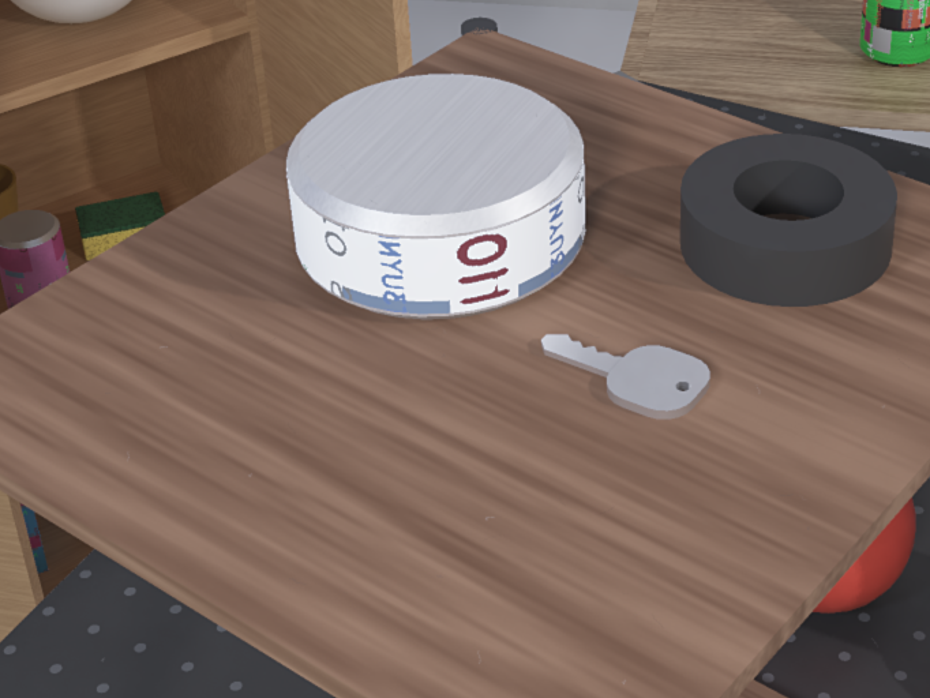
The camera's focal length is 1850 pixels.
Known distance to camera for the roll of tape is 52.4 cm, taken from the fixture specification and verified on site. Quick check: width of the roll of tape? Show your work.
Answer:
Depth = 52.4 cm, as given
Opposite edges: (681, 220), (893, 220)
Apparent size = 893 - 681 = 212 px
Actual size = depth · apparent size / focal length = 52.4 · 212 / 1850 = 6.0 cm
